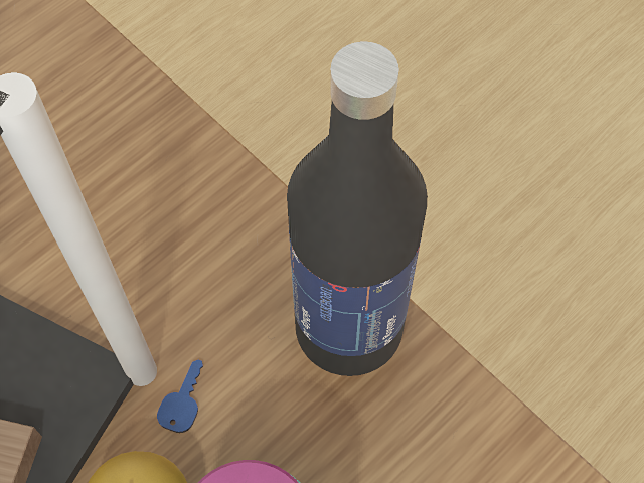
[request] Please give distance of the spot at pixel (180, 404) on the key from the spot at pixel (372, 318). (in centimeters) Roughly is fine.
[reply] 16cm
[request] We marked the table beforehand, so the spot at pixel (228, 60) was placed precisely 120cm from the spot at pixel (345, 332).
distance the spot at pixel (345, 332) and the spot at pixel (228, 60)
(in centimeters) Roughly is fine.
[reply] 120cm
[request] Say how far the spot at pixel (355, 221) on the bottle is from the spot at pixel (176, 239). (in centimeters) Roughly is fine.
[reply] 26cm
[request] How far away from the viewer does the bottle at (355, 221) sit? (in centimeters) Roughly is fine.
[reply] 52cm
